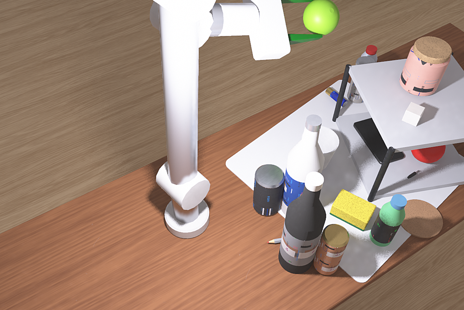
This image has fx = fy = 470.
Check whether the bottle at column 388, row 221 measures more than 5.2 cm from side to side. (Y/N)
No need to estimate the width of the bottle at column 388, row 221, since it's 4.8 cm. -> N
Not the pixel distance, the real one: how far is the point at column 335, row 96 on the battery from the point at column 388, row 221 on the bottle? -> I get 45.1 cm.
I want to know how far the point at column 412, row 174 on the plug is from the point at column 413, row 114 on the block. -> I get 20.3 cm.
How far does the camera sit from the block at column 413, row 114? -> That's 97 cm.
